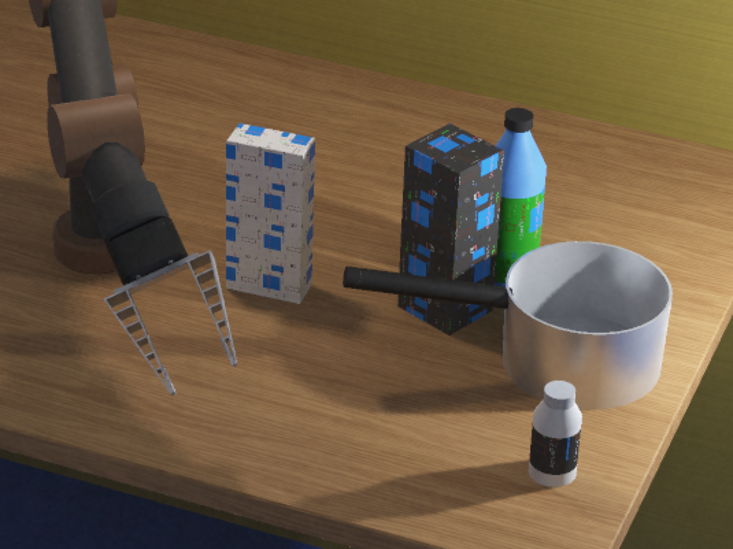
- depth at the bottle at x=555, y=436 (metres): 2.35
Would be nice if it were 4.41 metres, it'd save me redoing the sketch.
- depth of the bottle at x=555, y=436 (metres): 2.35
